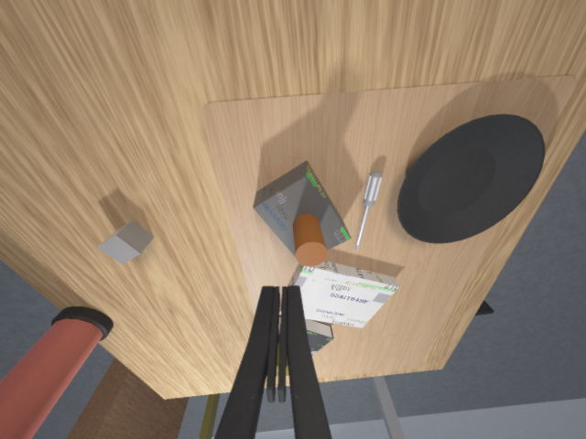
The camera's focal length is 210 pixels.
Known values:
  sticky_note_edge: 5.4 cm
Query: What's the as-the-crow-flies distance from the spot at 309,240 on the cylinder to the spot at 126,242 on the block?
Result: 23.9 cm
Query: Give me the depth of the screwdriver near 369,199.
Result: 28 cm
